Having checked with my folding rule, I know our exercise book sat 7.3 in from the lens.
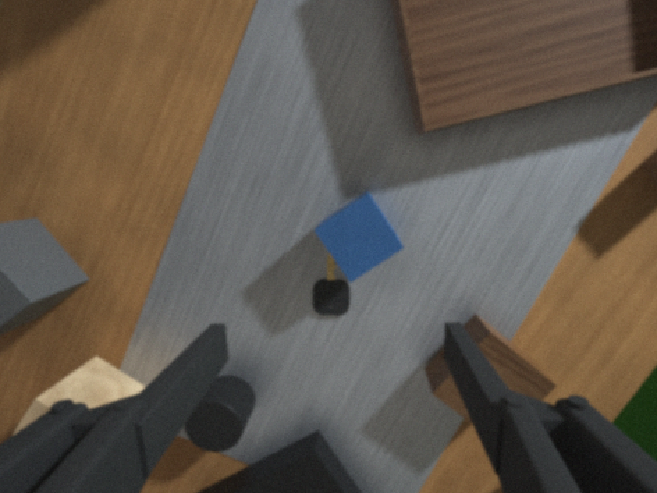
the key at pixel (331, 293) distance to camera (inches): 11.4
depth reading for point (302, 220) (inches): 11.2
